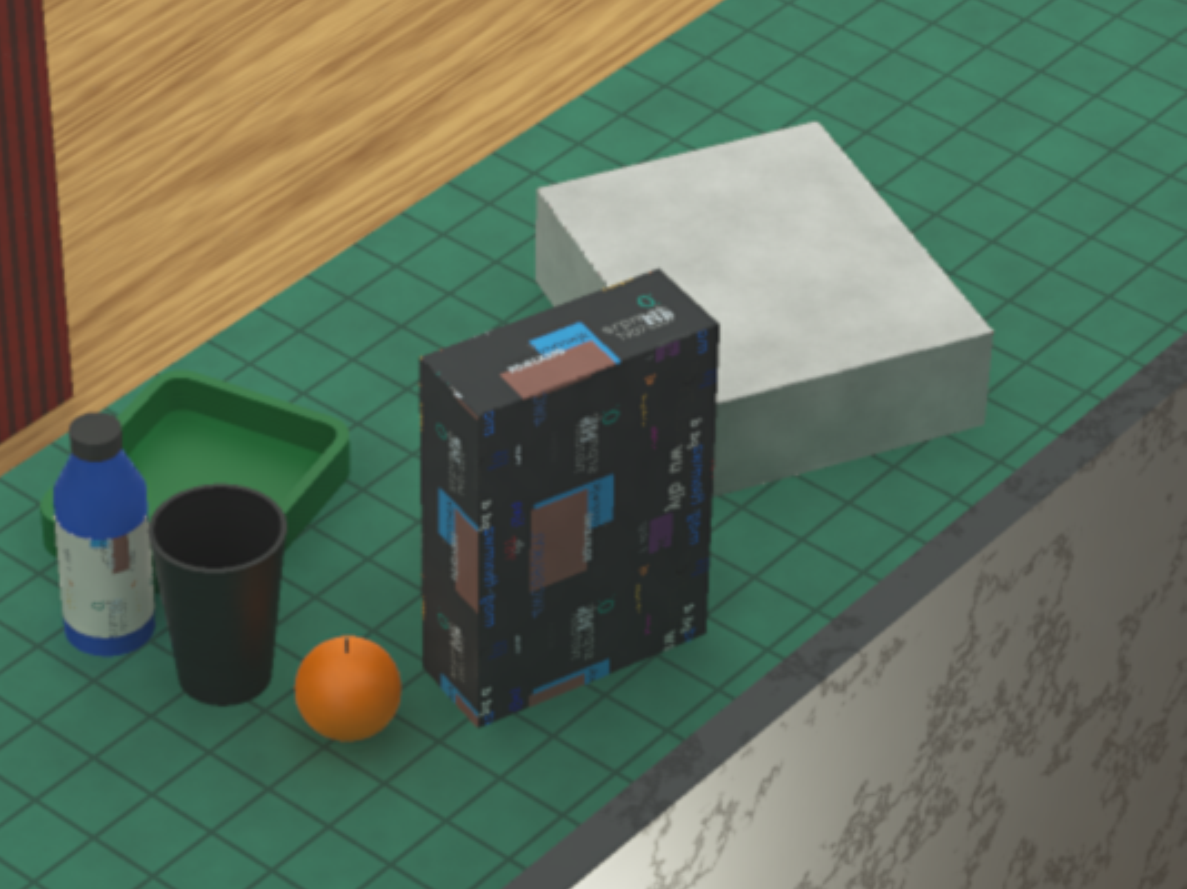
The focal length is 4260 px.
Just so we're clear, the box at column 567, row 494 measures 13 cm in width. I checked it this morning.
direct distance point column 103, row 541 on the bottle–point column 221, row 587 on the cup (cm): 7
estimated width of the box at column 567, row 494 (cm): 13
